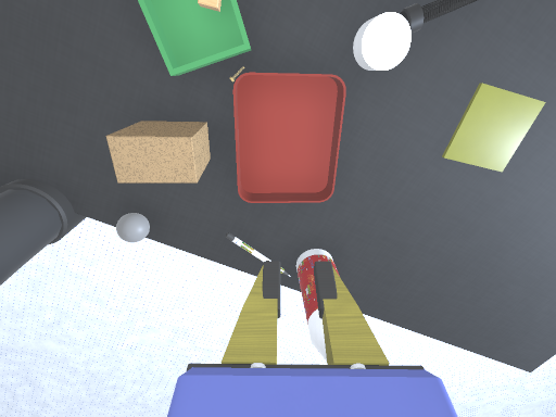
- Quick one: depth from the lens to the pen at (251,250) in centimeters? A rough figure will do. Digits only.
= 41
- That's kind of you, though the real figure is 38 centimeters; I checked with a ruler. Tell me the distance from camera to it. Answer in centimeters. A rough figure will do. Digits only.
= 38
